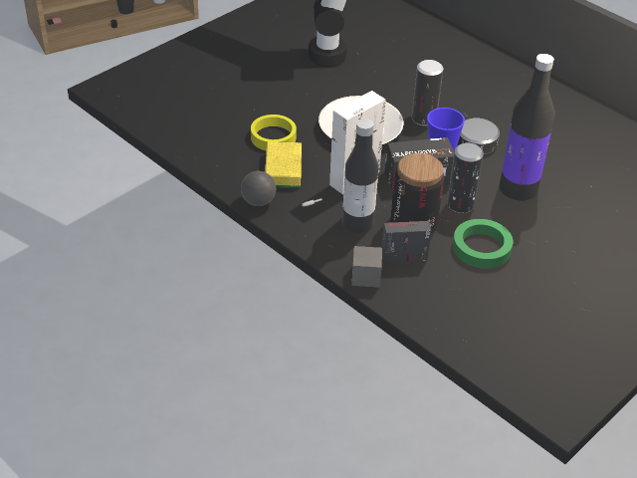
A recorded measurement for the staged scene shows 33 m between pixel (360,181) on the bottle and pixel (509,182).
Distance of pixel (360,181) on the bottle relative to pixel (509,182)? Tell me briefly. 33 m can't be right. It looks like about 33 cm.
